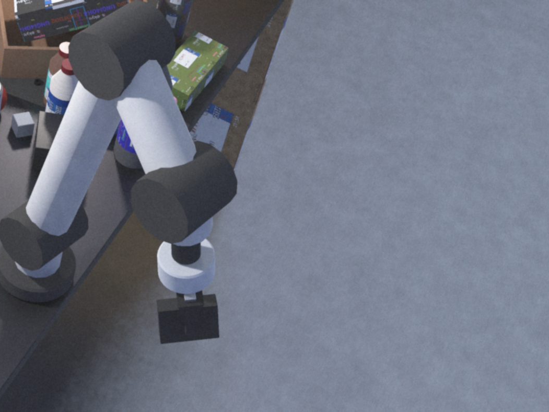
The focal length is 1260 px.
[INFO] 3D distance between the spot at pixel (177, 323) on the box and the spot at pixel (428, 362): 1.39 m.
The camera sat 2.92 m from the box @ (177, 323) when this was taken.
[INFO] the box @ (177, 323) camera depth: 2.92 m.
